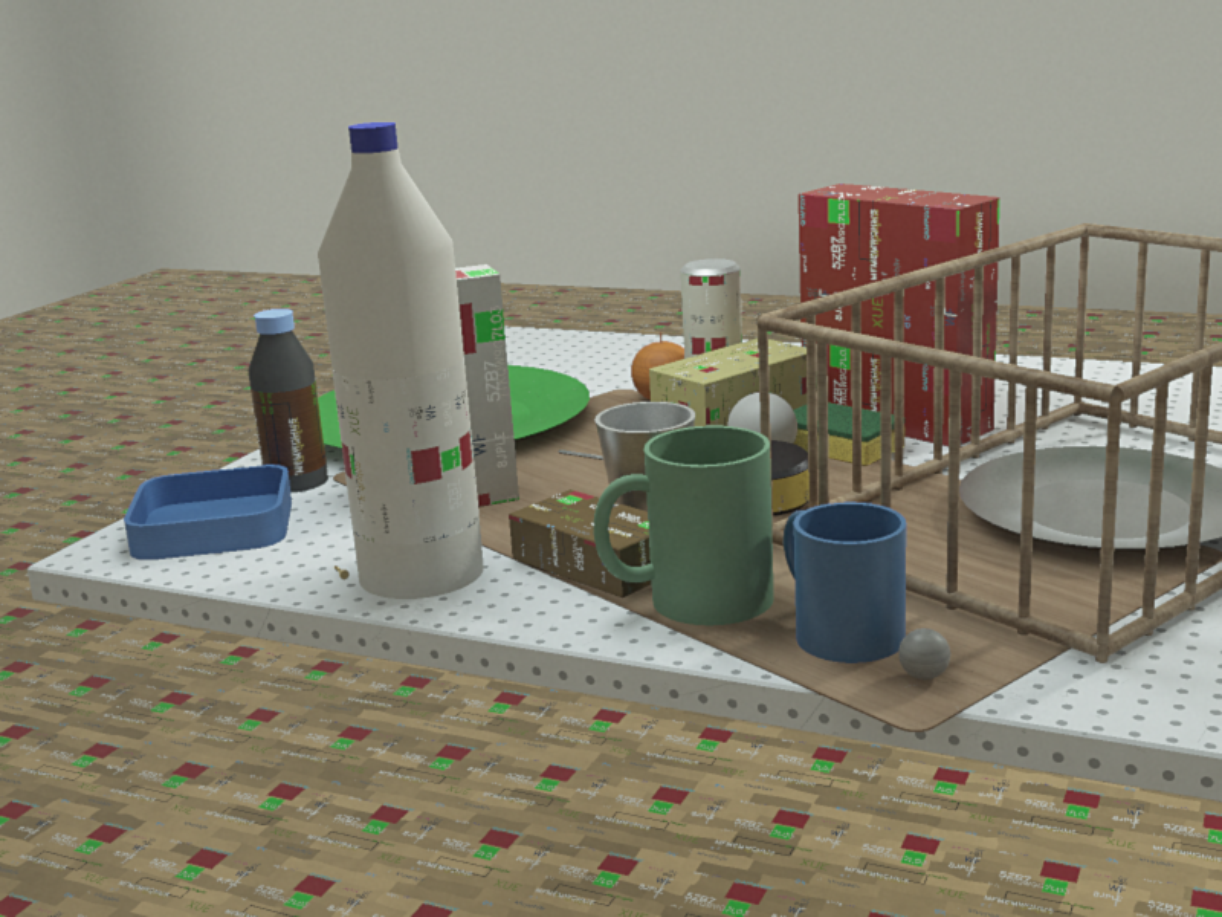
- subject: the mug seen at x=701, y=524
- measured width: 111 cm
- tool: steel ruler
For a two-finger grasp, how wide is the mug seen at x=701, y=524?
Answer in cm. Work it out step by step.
111 cm can't be right, so I'll go by the picture.
Distance ≈ 93.8 cm
Endpoints: (593, 528), (770, 524)
Size in pixels = √((770 - 593)² + (528 - 524)²) = 177 px
Focal length ≈ 1490 px
Real size = distance · size in pixels / focal length = 93.8 · 177 / 1490 = 11.1 cm
